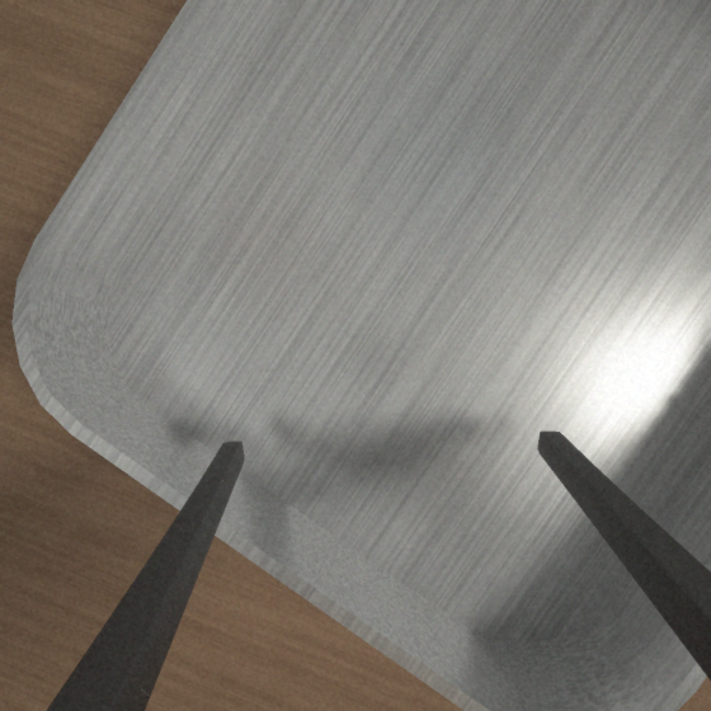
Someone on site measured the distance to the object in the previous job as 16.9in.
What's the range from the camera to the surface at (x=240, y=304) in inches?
5.3

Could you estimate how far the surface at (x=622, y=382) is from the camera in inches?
5.1

